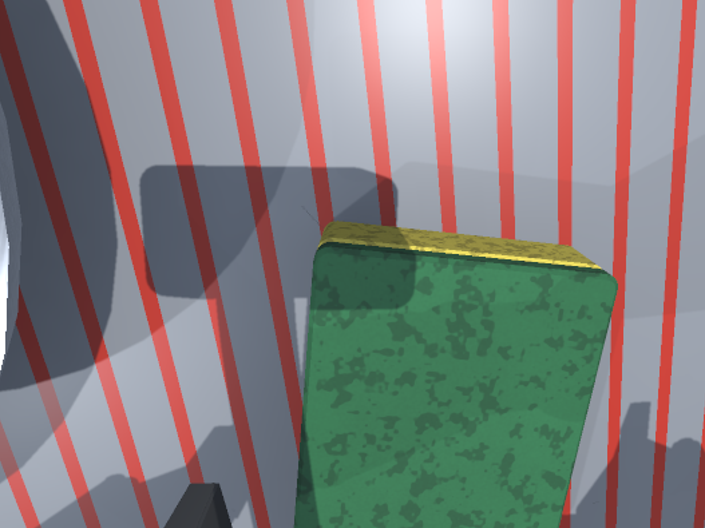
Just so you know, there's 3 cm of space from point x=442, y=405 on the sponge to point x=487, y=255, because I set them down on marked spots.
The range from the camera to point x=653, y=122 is 10 cm.
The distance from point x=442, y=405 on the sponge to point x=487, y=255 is 3 cm.
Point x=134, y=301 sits 12 cm from the camera.
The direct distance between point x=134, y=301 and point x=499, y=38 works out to 9 cm.
